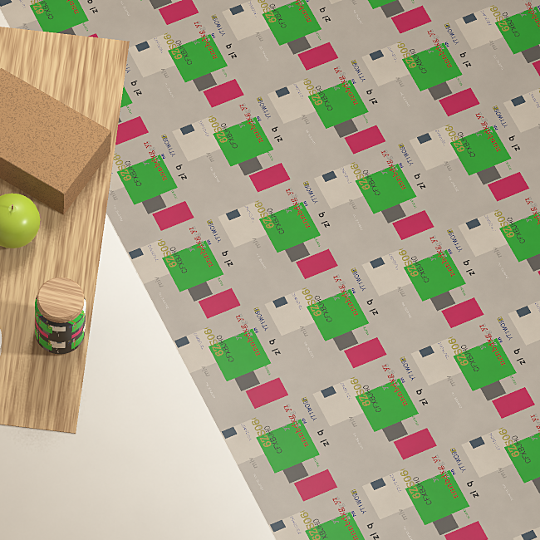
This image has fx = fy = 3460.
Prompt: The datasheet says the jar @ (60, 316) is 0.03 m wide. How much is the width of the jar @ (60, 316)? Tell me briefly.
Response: Measured across, the jar @ (60, 316) comes to 0.03 m.

